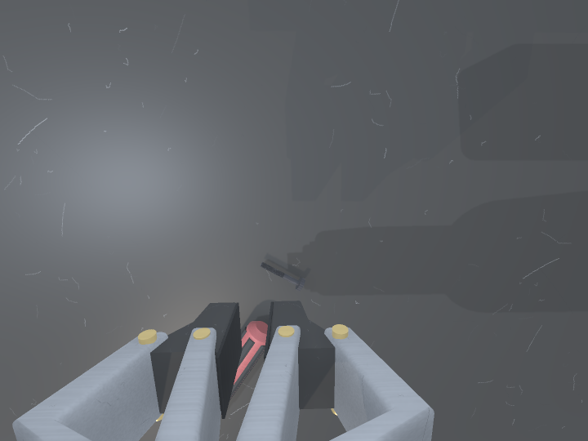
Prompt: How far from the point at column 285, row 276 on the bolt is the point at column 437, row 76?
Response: 121 millimetres or so.

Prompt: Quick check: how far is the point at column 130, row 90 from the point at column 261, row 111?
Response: Roughly 62 millimetres.

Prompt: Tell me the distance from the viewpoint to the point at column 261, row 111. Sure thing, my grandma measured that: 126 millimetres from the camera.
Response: Based on your figure, 126 millimetres.

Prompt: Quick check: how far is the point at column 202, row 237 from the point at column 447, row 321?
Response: Straight line: 146 millimetres.

